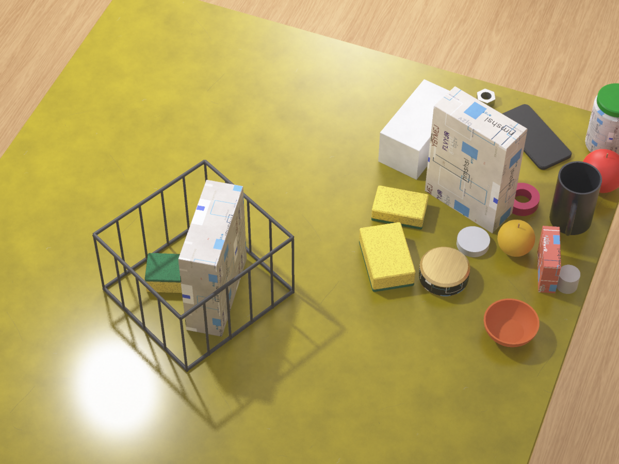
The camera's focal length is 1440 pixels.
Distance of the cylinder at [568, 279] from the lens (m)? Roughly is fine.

2.4 meters

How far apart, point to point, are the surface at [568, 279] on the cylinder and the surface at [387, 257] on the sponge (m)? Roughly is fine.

0.3 meters

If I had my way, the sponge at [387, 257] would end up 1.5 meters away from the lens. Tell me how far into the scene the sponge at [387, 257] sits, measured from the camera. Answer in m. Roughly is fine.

2.4 meters

